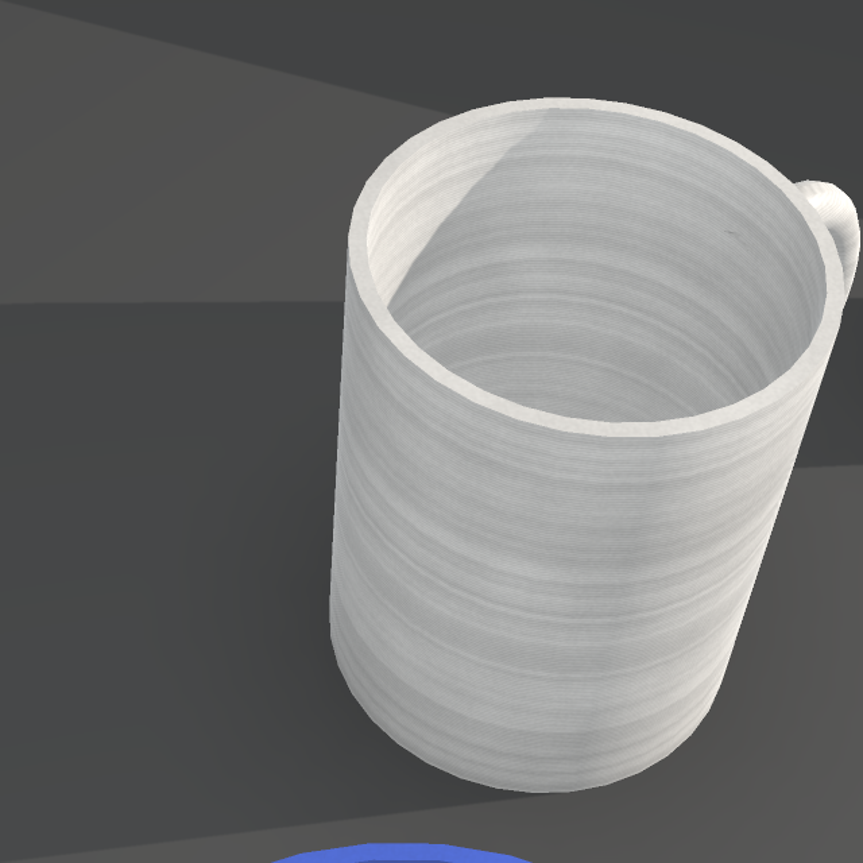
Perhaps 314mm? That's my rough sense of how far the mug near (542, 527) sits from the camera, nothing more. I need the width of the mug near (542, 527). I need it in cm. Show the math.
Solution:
Distance ≈ 31.3 cm
Endpoints: (342, 371), (776, 515)
Size in the image = √((776 - 342)² + (515 - 371)²) = 457 px
Focal length ≈ 1820 px
Real size = distance × size in the image / focal length = 31.3 × 457 / 1820 = 7.9 cm
